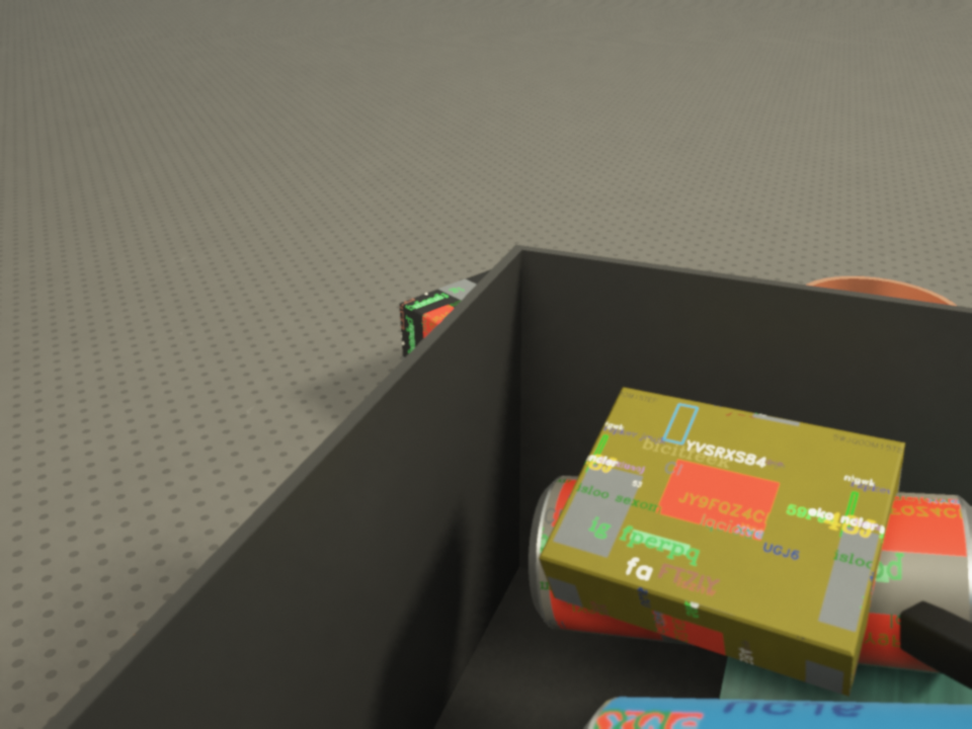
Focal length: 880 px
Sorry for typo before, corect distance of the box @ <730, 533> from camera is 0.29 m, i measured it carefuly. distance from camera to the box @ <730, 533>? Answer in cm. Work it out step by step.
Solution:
Distance from the camera: about 29.0 cm (your figure)
No estimate is needed, so the answer is 29.0 cm.
